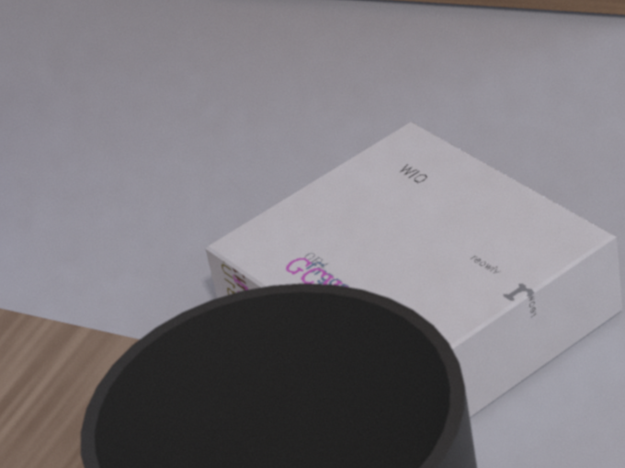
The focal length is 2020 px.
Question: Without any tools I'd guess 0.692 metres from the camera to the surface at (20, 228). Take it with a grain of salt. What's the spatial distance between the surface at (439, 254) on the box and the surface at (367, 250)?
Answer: ~0.02 metres

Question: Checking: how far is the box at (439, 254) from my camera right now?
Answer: ~0.543 metres

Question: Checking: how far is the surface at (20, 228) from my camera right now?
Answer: ~0.629 metres

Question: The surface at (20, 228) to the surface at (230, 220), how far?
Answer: ~0.067 metres

